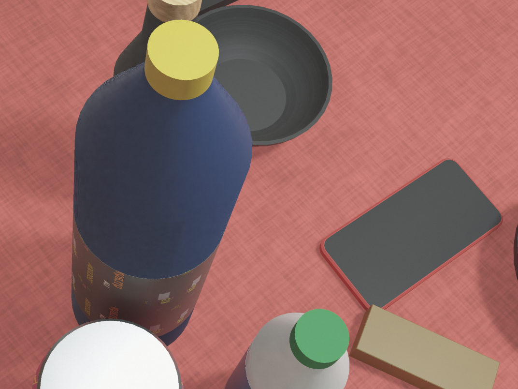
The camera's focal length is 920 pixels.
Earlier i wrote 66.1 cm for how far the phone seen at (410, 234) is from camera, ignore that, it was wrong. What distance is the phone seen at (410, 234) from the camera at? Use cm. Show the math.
Real size ~ 6.9 cm
Edges: (385, 197), (438, 270)
Size in pixels = sqrt((438 - 385)**2 + (270 - 197)**2) = 90 px
Depth = focal length * real size / size in pixels = 920 * 6.9 / 90 = 70.5 cm
